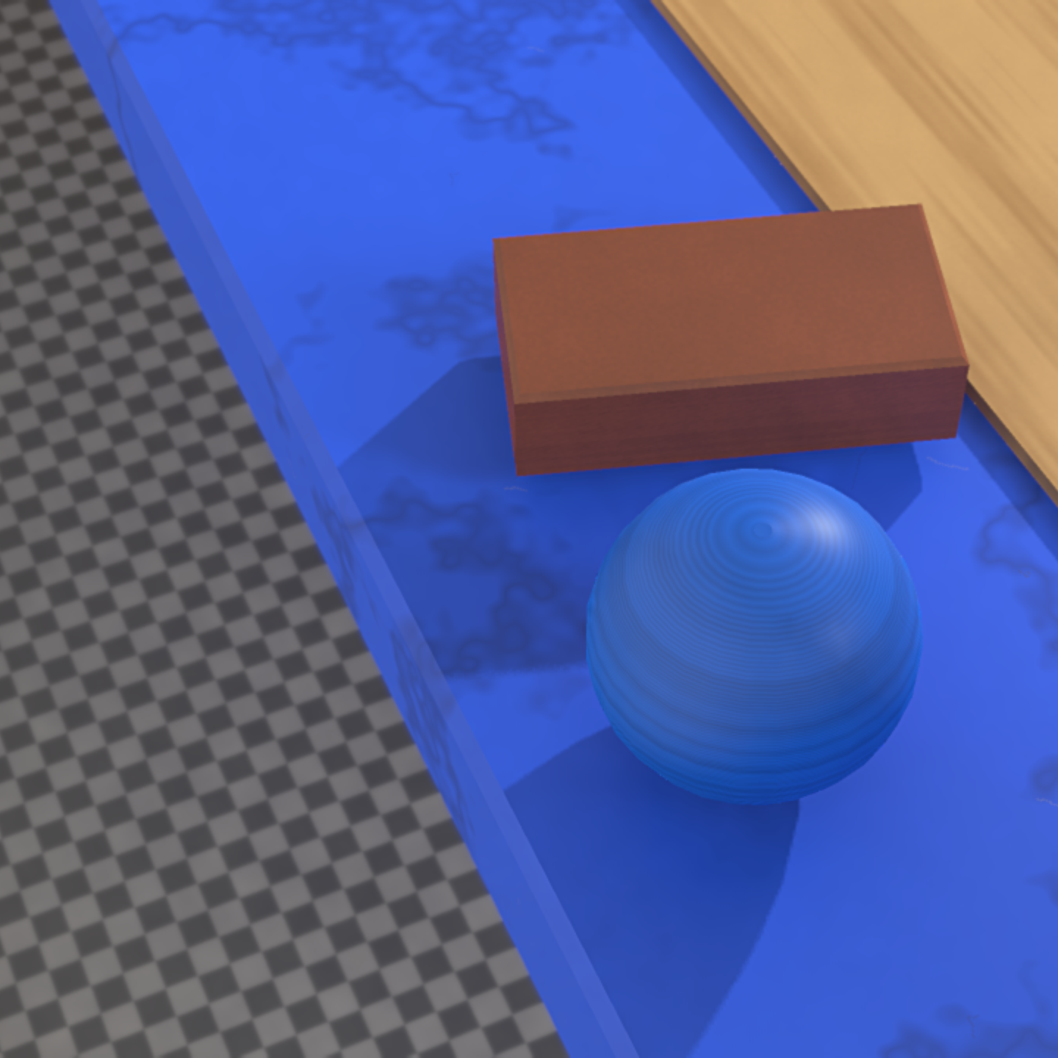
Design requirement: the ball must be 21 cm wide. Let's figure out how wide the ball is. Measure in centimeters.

approx. 3.8 cm

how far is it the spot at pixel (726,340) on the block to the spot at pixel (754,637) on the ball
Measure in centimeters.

approx. 6.3 cm

